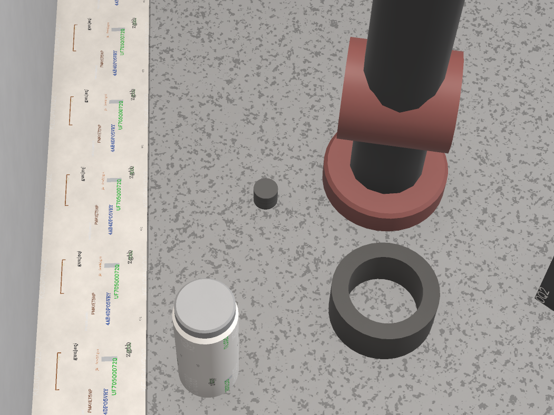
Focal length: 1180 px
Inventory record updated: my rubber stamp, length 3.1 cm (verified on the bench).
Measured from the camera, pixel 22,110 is 215.6 cm away.
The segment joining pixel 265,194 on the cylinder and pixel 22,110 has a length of 99.4 cm.
